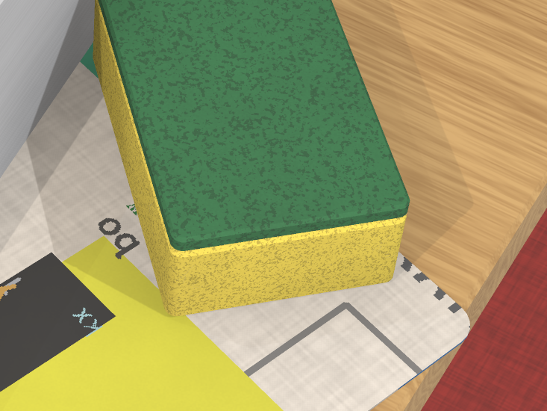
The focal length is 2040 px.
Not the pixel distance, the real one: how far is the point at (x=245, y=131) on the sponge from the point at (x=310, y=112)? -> 2.2 cm
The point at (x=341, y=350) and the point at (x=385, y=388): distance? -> 1.8 cm
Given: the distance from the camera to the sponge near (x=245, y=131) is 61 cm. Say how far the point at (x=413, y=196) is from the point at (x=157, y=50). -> 9.5 cm
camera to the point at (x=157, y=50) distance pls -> 62.8 cm
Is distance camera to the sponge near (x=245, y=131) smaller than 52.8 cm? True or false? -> false
